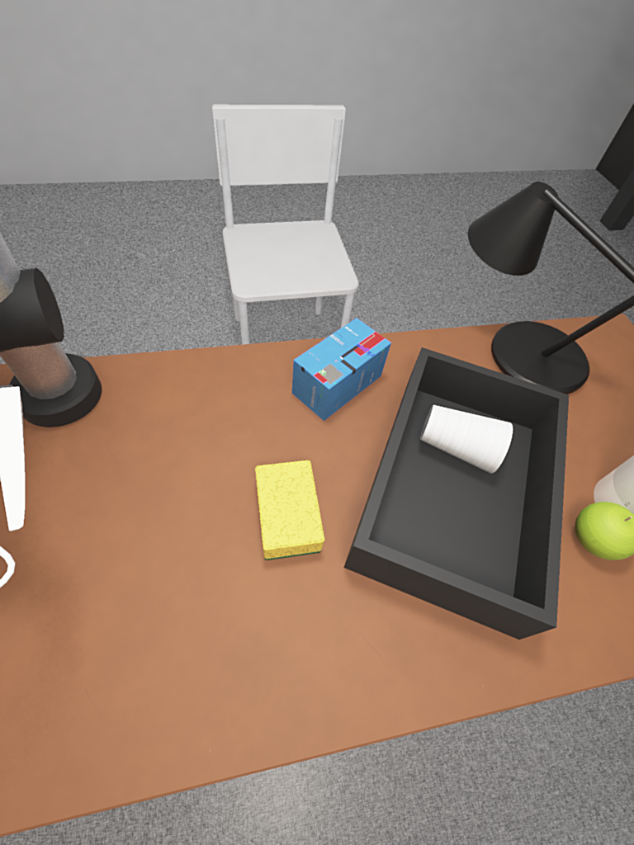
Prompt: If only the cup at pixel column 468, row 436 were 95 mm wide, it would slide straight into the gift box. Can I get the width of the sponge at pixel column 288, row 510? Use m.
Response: 0.065 m

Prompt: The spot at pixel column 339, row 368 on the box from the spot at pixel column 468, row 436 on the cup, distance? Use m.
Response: 0.183 m

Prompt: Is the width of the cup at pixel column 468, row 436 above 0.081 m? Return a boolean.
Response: false

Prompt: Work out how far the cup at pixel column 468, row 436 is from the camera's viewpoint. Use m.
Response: 0.534 m

